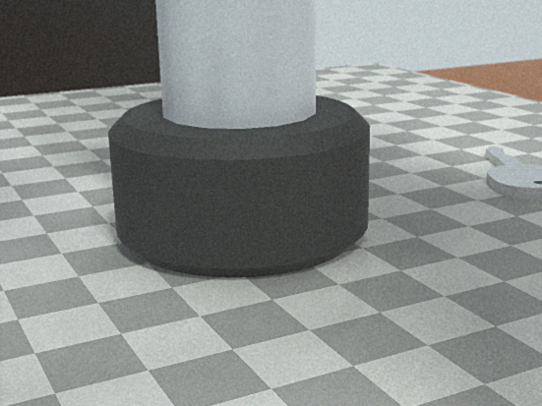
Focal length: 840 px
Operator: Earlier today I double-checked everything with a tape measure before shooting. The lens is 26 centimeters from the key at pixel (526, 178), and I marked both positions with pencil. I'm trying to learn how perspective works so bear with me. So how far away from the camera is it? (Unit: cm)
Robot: 26
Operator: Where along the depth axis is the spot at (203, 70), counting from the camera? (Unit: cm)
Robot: 19.6
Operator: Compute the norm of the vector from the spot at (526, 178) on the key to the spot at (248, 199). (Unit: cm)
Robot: 11
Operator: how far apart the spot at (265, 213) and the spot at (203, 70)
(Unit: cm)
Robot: 3.6
